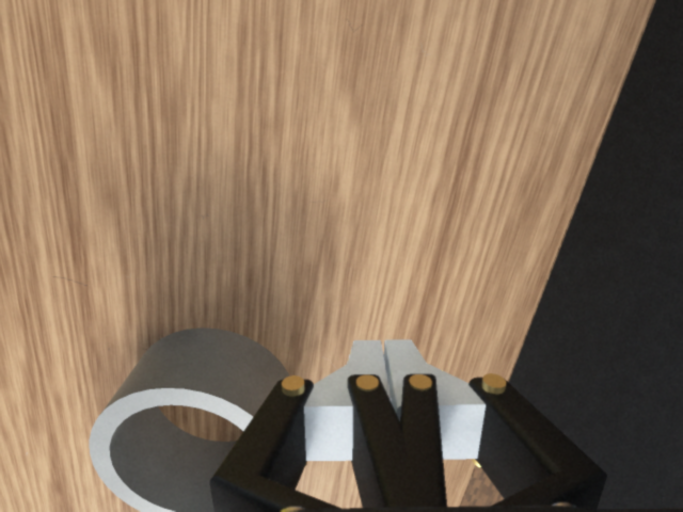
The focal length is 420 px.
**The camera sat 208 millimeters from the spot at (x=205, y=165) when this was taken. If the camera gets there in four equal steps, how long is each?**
52 millimeters

